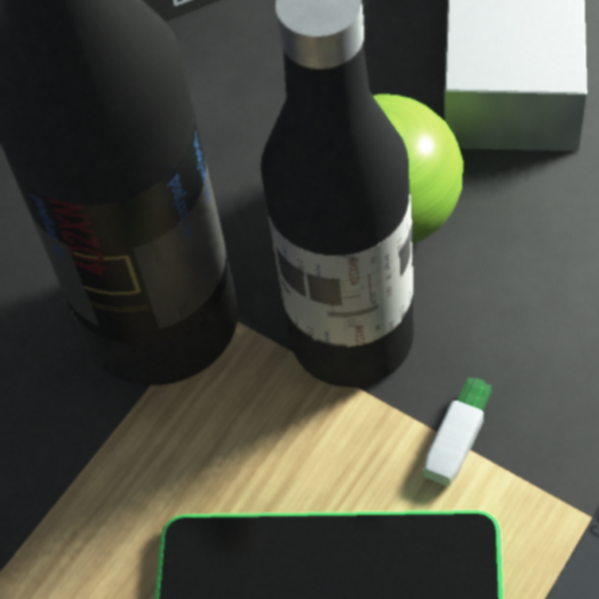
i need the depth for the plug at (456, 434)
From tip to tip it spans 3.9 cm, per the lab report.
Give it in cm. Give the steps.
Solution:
Physical size ≈ 3.9 cm (from the question)
Edges: (434, 481), (481, 379)
Size in the image = √((481 - 434)² + (481 - 379)²) = 112 px
Focal length ≈ 1450 px
Distance = focal length · physical size / size in the image = 1450 · 3.9 / 112 = 50.5 cm
